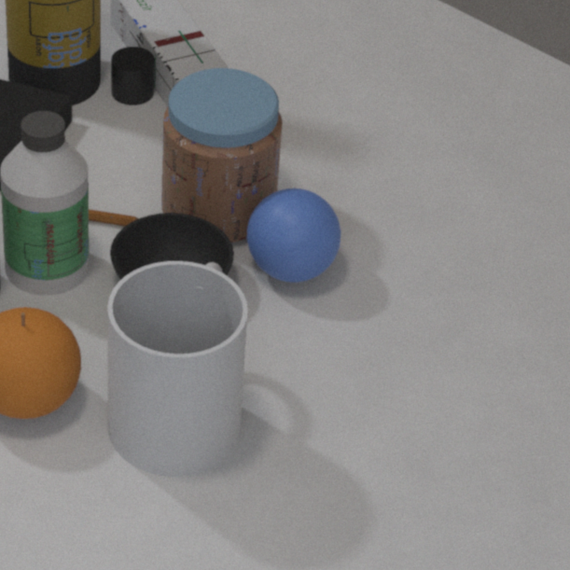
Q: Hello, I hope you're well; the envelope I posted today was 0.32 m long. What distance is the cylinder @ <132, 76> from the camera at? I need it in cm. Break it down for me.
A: Physical span ≈ 3.5 cm
Edges: (111, 76), (154, 76)
Span in pixels = 154 - 111 = 43 px
Focal length ≈ 1870 px
Depth = focal length × physical span / span in pixels = 1870 × 3.5 / 43 = 152.2 cm
